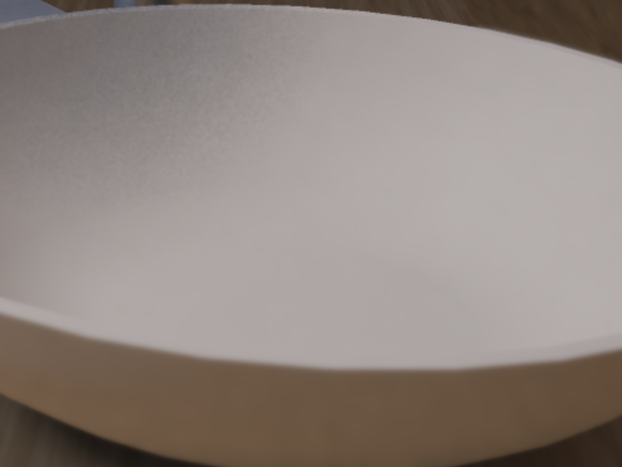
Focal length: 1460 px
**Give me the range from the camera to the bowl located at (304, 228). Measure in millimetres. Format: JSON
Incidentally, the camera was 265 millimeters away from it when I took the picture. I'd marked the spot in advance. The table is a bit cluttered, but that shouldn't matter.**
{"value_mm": 265}

